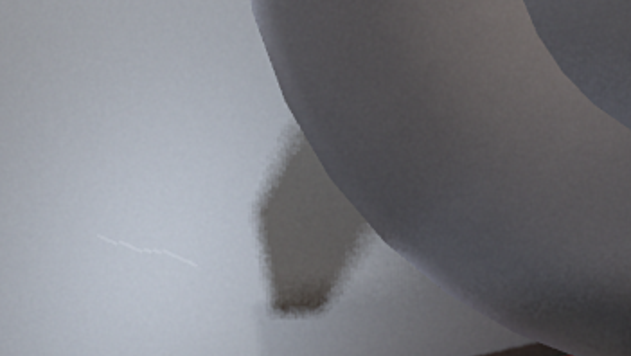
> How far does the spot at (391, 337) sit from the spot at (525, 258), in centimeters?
3.8 centimeters.
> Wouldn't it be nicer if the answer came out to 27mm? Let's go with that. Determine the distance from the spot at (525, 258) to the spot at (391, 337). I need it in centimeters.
3.8 centimeters.
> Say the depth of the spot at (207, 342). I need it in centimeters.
17.4 centimeters.
